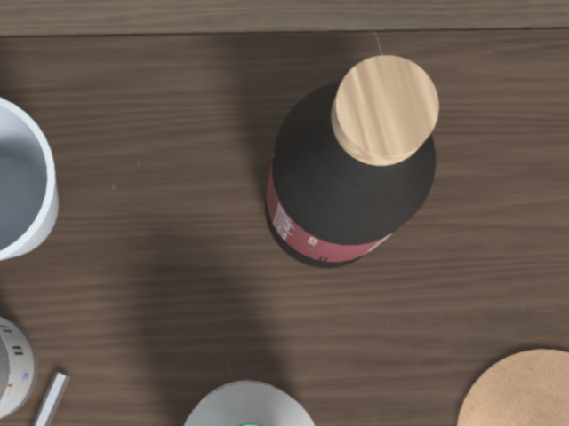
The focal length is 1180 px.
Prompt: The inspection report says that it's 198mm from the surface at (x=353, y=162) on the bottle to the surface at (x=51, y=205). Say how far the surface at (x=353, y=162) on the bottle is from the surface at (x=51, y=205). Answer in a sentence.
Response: It comes to 198mm.

